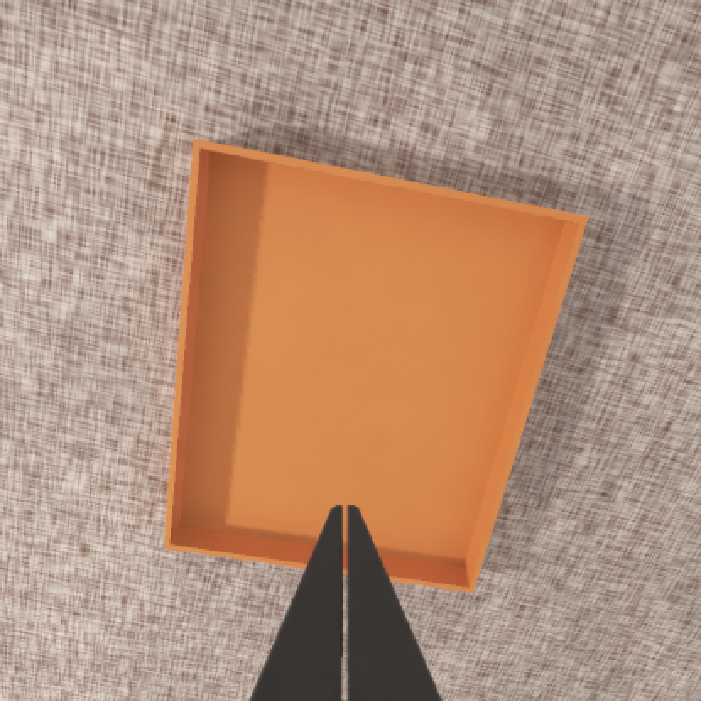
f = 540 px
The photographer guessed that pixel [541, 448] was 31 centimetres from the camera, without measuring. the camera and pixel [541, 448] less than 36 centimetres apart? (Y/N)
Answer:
Y.
